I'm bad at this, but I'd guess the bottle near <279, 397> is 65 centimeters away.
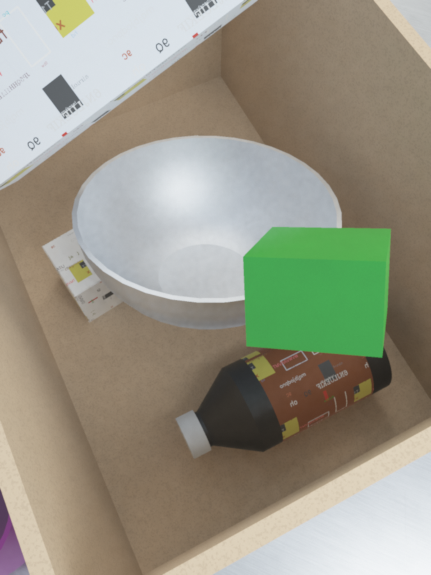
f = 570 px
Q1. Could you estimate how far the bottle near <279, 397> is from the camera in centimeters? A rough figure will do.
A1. 37

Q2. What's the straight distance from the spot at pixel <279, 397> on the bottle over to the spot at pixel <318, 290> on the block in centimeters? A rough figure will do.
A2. 15

